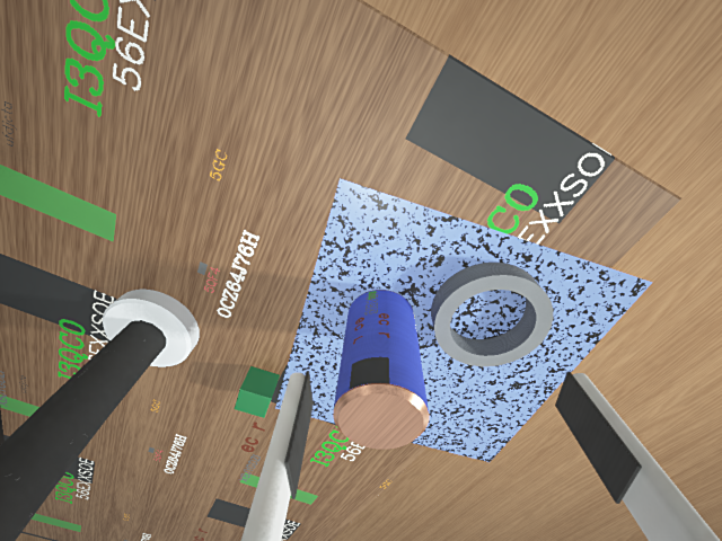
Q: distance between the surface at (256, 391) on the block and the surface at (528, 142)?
around 34.4 centimetres
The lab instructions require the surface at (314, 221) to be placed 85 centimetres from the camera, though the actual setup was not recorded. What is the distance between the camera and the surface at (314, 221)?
around 28 centimetres
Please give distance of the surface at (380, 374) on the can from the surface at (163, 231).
around 23.5 centimetres
